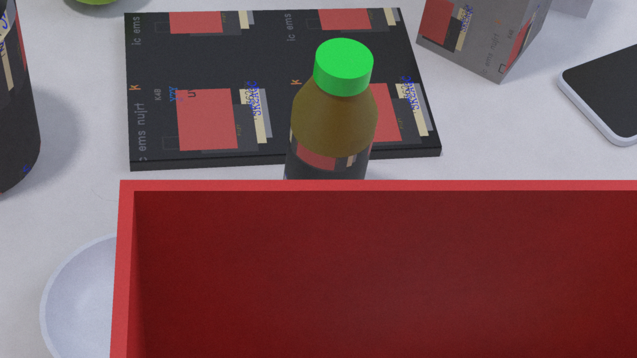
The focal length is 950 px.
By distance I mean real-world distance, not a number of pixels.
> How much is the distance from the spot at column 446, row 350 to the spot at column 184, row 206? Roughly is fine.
Roughly 15 cm in a straight line.
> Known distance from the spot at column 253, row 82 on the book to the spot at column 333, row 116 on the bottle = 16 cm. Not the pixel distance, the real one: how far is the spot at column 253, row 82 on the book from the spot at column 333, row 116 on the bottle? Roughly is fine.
16 cm
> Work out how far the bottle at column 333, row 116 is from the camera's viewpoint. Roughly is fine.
52 cm.
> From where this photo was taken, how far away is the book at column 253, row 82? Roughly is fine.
That's 67 cm.
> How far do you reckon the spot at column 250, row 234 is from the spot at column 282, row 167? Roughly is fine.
I get 29 cm.
